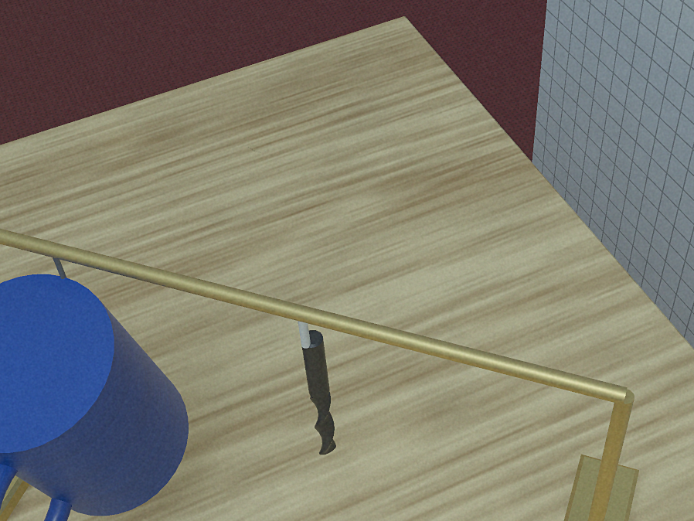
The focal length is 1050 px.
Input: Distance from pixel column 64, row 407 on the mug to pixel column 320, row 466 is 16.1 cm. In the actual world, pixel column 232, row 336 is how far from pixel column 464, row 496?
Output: Approximately 15.1 cm
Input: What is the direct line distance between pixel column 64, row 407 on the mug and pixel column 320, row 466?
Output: 16.1 cm
